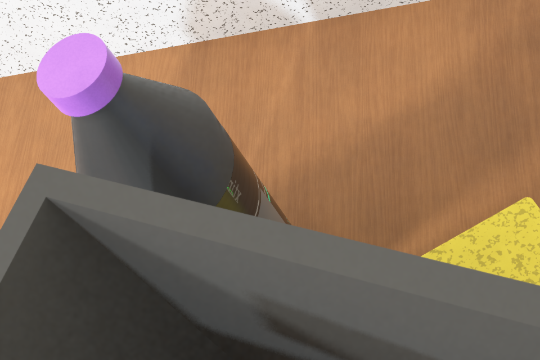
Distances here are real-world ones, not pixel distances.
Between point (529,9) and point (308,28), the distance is 14cm.
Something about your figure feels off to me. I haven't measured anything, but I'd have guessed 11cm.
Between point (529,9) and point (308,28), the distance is 14cm.
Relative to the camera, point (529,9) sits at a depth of 54cm.
